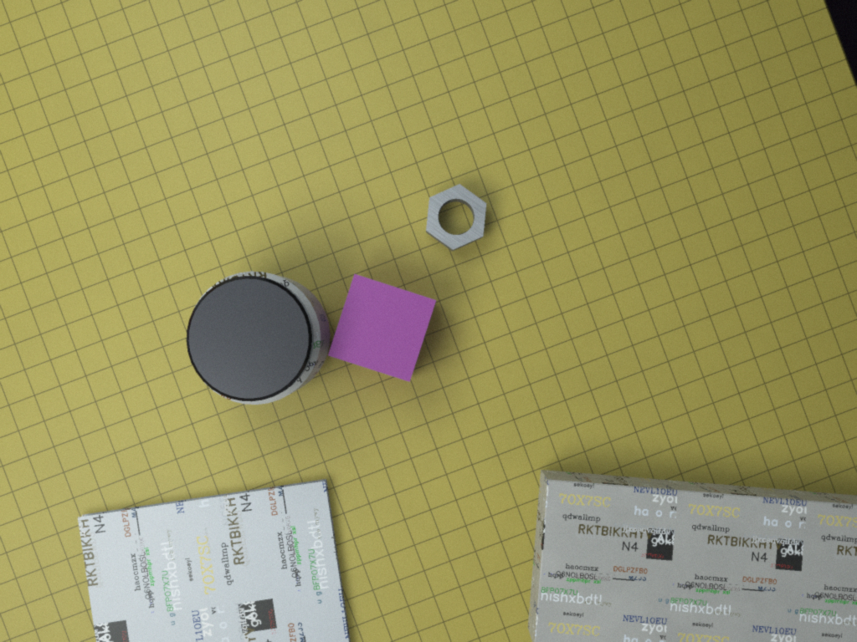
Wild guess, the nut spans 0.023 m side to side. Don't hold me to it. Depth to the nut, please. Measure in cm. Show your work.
Actual span ≈ 4.4 cm
Edge pixels: (426, 231), (485, 204)
Apparent span = sqrt((485 - 426)^2 + (231 - 204)^2) = 65 px
Focal length ≈ 1140 px
Distance = focal length * actual span / apparent span = 1140 * 4.4 / 65 = 77.2 cm
